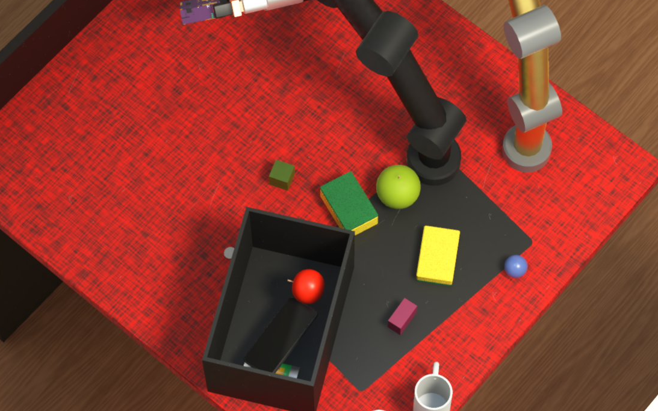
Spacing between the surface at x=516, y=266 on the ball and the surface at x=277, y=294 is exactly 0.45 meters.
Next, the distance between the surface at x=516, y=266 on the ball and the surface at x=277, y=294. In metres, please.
The answer is 0.45 meters.
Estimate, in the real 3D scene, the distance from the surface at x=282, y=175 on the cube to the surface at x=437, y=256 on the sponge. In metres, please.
Straight line: 0.34 meters.
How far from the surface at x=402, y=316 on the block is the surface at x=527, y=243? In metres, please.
It comes to 0.29 meters.
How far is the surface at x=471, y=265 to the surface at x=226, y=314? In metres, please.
It comes to 0.49 meters.
